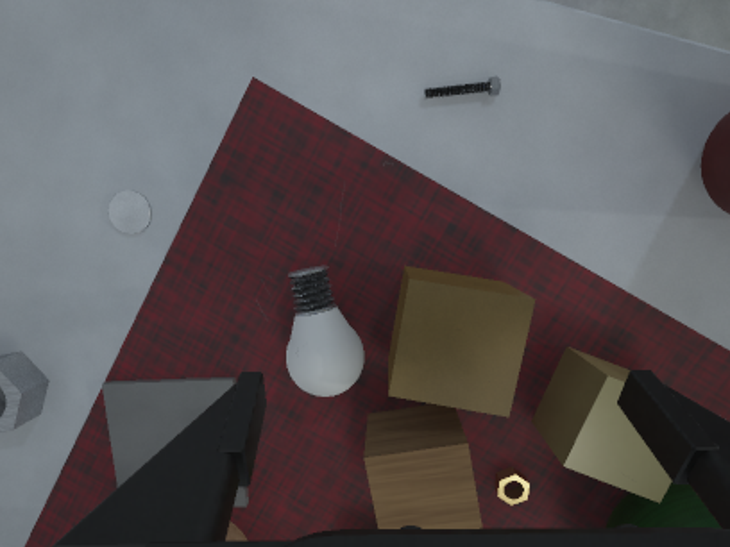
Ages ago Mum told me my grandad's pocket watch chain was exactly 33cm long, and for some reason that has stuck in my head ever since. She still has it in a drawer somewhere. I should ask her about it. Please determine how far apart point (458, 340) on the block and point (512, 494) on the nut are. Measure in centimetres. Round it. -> 10cm
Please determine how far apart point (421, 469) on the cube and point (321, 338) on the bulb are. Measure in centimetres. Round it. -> 6cm
